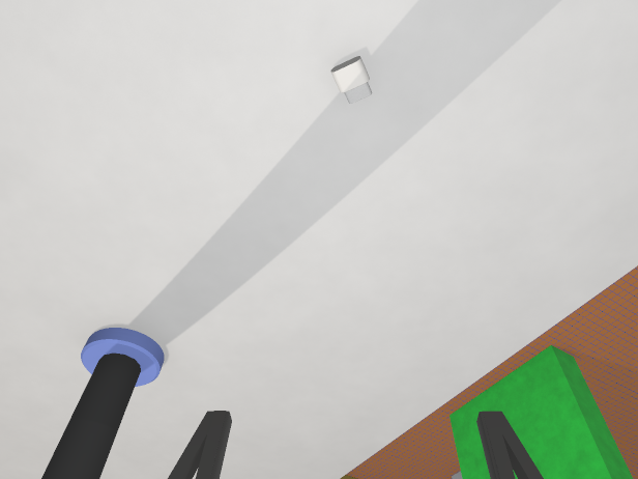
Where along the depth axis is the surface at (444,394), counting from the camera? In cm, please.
60.4 cm

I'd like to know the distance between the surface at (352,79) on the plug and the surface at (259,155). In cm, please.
10.4 cm

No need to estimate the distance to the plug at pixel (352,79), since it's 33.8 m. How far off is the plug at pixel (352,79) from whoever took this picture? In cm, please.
Roughly 33.8 cm. The 33.8 m figure must have the wrong number or unit.

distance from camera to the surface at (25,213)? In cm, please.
44 cm

